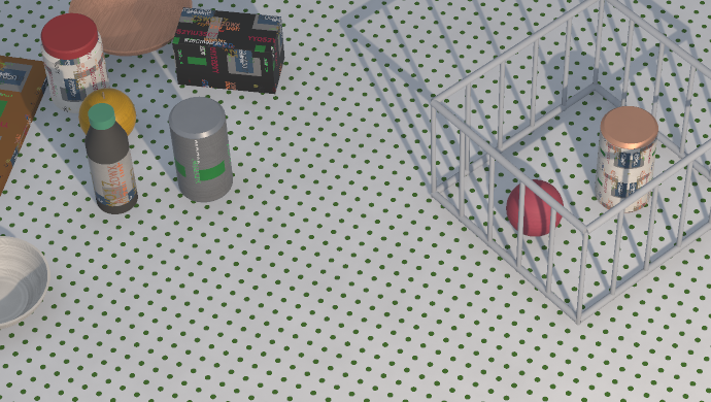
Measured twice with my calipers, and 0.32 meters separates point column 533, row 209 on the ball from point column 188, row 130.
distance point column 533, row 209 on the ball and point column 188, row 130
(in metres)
0.32 meters
